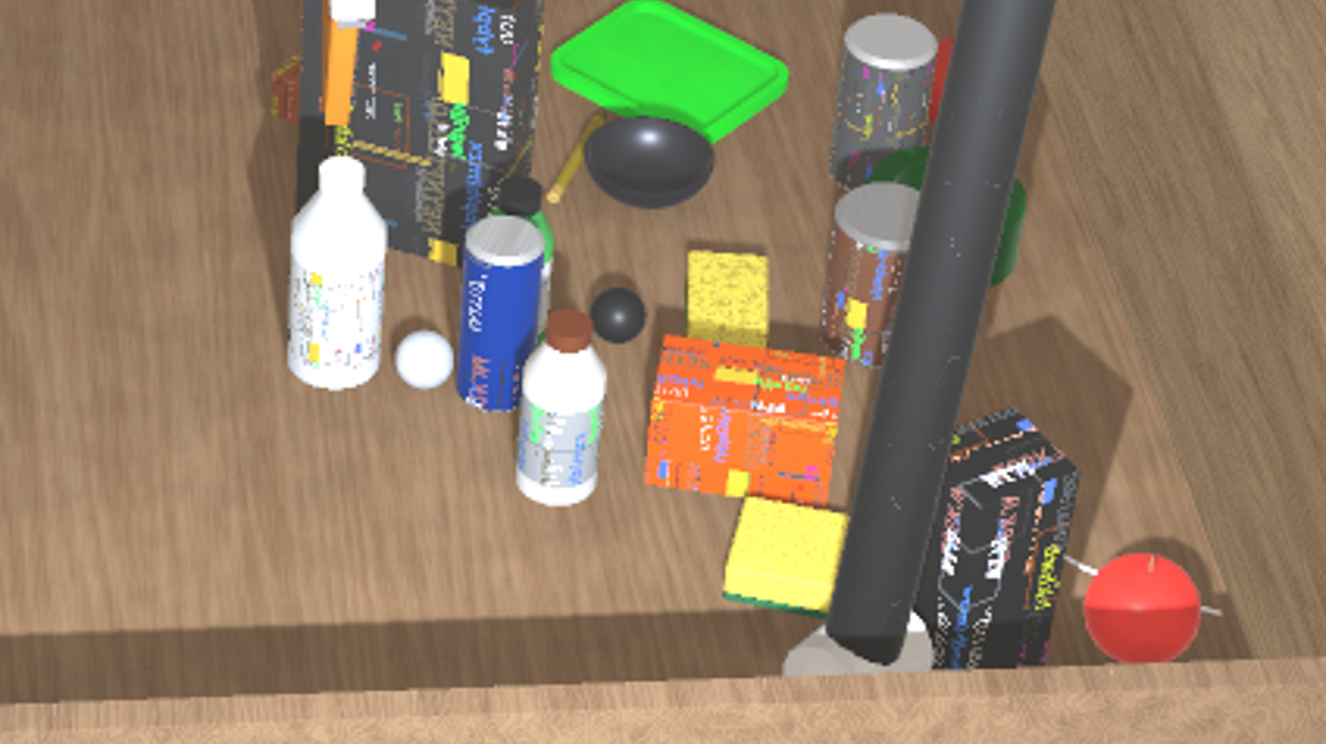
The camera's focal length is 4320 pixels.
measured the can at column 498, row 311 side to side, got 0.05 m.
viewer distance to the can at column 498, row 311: 2.87 m
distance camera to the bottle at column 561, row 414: 2.81 m
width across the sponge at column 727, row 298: 0.06 m
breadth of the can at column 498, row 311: 0.05 m
